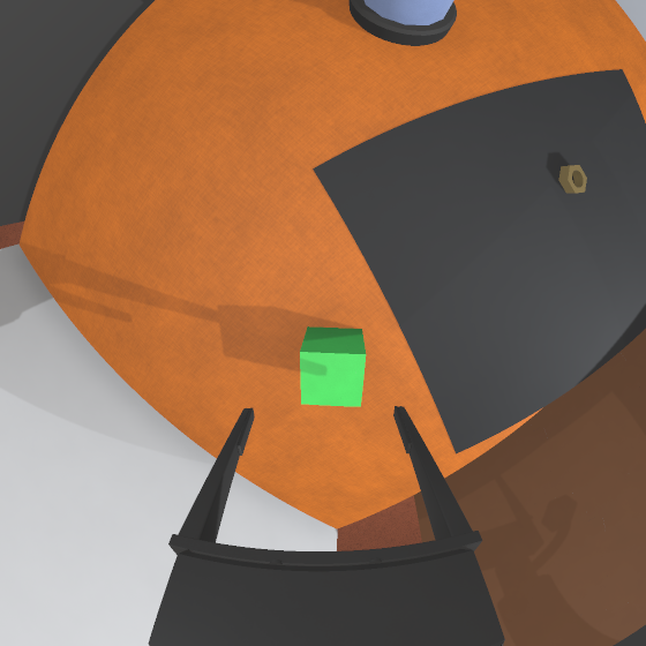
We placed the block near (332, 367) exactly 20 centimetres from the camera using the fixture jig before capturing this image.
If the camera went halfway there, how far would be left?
10 centimetres

